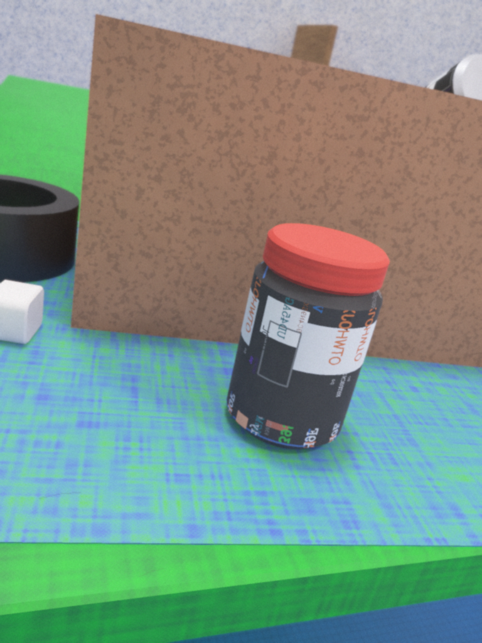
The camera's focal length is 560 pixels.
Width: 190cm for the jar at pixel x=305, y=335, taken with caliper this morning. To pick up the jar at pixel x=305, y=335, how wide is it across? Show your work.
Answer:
190cm can't be right, so I'll go by the picture.
Depth ~ 26.0 cm
Edges: (243, 322), (365, 353)
Apparent size = sqrt((365 - 243)**2 + (353 - 322)**2) = 126 px
True size = depth * apparent size / focal length = 26.0 * 126 / 560 = 5.8 cm
